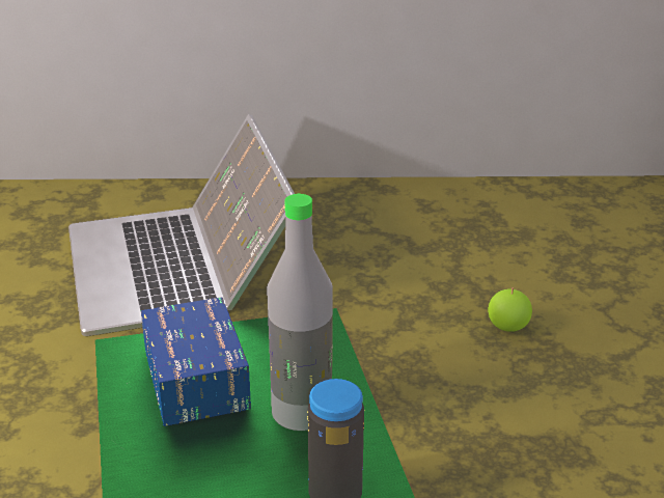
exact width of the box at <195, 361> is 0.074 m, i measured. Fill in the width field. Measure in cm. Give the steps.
Real size = 7.4 cm, as given
No estimate is needed, so the answer is 7.4 cm.
